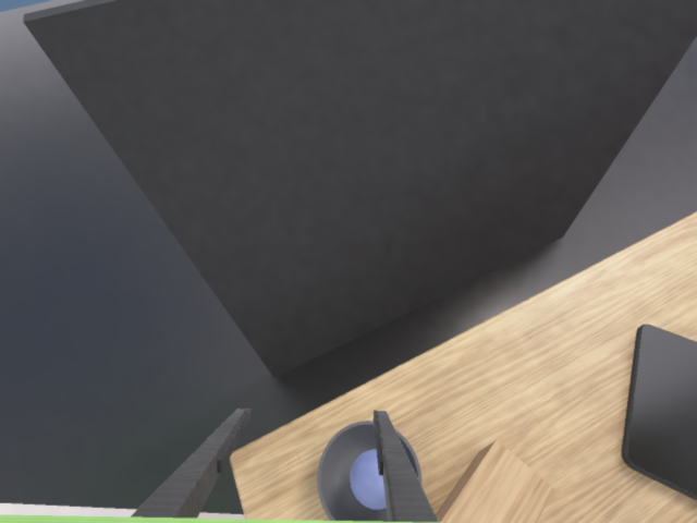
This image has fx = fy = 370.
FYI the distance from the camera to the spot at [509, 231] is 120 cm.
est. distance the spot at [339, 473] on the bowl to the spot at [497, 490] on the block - 13.9 cm
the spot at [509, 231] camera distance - 120 cm
